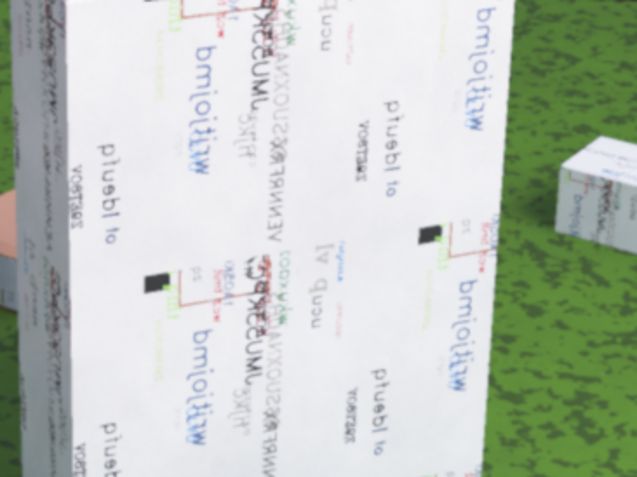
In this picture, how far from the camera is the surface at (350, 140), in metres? roughly 0.792 m
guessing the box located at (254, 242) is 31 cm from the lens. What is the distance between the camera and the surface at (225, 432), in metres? roughly 0.82 m
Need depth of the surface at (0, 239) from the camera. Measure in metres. roughly 1.031 m
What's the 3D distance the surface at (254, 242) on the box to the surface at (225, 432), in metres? roughly 0.074 m
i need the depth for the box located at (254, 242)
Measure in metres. roughly 0.792 m
